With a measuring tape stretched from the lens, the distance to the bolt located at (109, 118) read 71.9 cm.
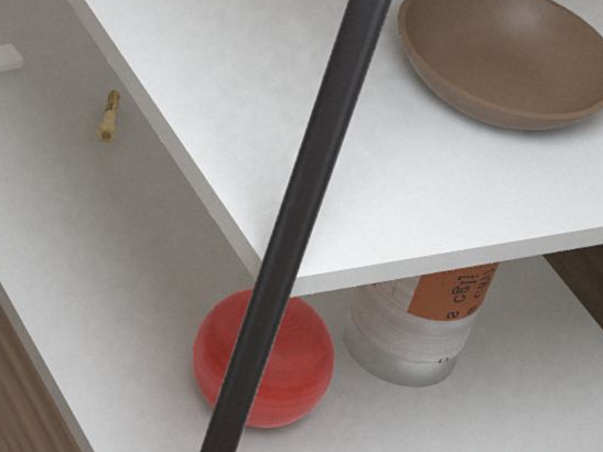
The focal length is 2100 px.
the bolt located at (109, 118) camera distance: 71.9 cm
